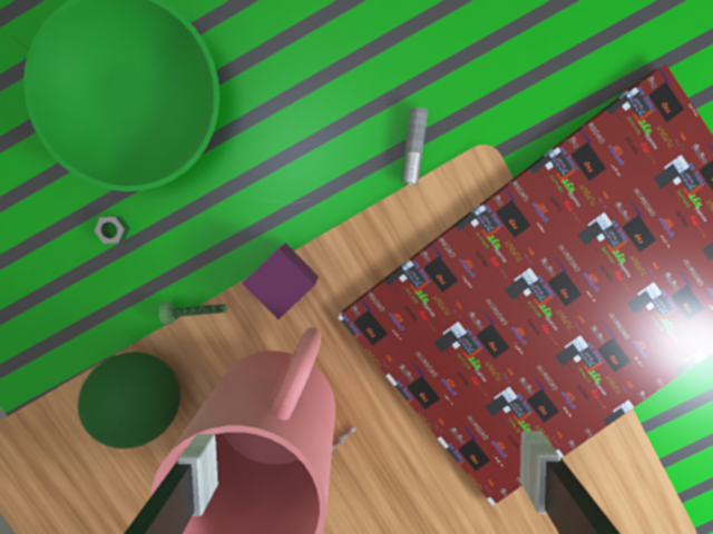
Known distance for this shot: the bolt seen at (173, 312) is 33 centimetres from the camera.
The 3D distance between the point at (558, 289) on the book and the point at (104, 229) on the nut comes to 30.4 centimetres.
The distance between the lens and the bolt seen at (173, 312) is 33 centimetres.
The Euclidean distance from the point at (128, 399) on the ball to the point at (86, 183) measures 14.6 centimetres.
